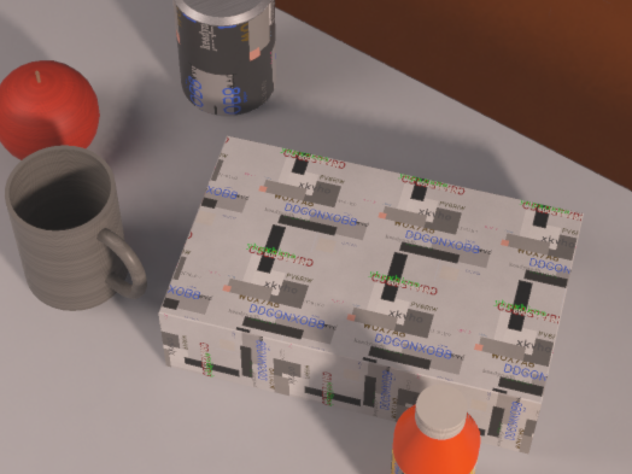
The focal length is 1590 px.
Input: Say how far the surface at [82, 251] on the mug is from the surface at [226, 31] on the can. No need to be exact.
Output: Approx. 20 centimeters.
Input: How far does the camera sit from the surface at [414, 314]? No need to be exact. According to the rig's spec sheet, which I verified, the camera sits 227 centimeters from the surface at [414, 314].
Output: 227 centimeters.
